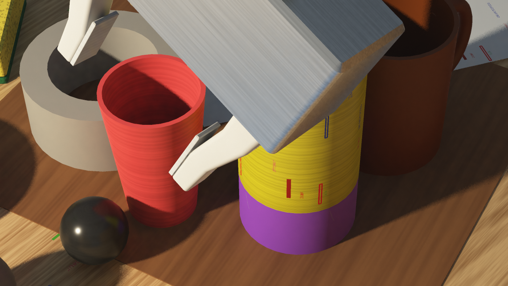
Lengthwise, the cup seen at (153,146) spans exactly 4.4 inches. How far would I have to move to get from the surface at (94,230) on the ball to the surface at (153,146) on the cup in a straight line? Straight line: 2.6 inches.
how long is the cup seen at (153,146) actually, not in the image 4.4 inches.
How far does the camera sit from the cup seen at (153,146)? The depth is 25.9 inches.
